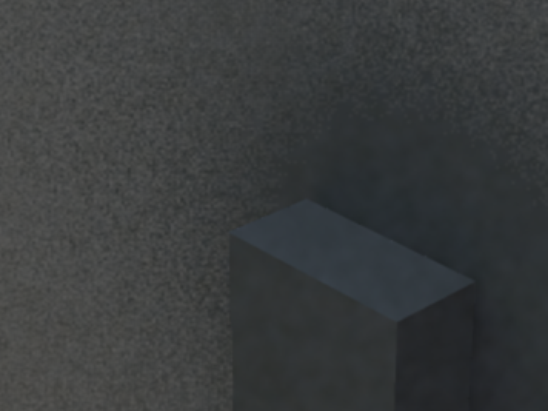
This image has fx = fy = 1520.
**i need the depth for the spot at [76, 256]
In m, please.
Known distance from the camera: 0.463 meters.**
0.463 meters

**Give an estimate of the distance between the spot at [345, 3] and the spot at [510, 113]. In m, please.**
approx. 0.049 meters

